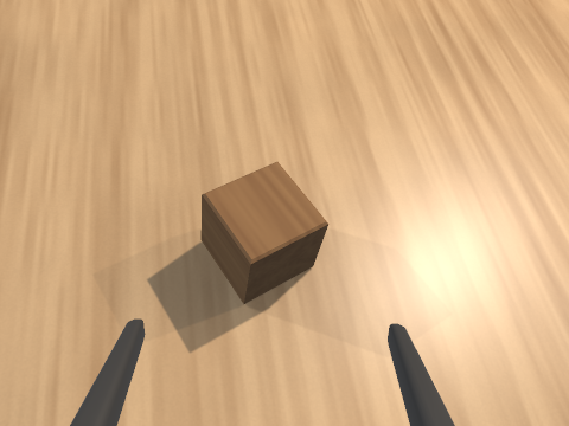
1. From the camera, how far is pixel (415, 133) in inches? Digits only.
8.7
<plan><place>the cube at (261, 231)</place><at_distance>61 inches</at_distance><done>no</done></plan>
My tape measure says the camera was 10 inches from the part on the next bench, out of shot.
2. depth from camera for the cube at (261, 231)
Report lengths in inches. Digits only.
5.9
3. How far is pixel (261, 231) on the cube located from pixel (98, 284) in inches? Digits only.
2.2
